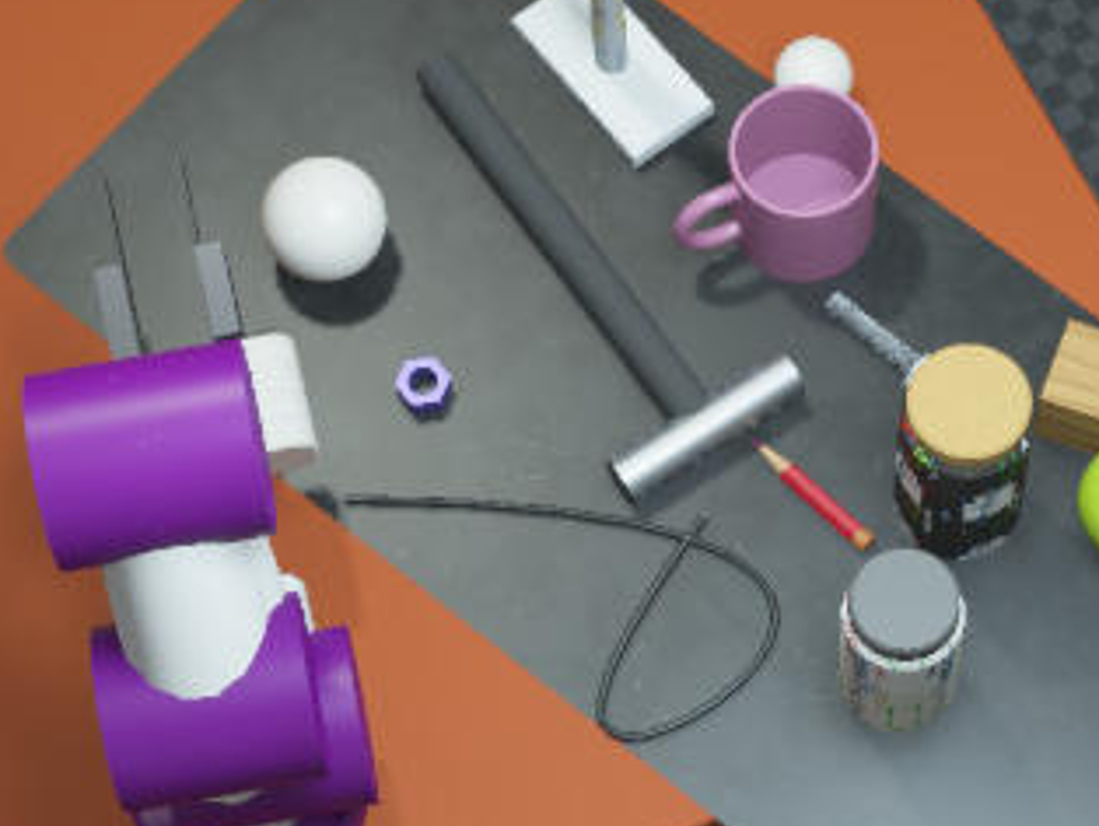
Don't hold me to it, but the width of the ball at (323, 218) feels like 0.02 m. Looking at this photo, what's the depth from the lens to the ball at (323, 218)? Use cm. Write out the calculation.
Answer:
True span ≈ 6.4 cm
Opposite edges: (260, 220), (383, 220)
Span in pixels = 383 - 260 = 123 px
Focal length ≈ 3760 px
Depth = focal length * true span / span in pixels = 3760 * 6.4 / 123 = 195.6 cm
